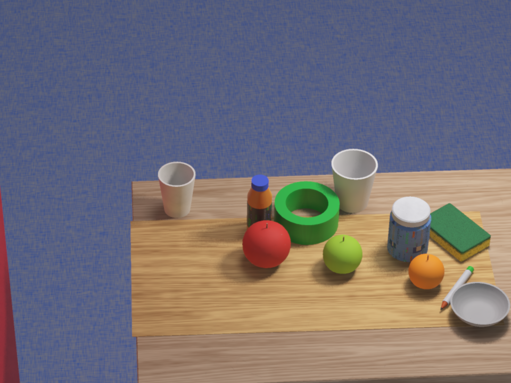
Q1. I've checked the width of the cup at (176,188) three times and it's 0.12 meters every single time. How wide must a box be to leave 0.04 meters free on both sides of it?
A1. 0.2 meters

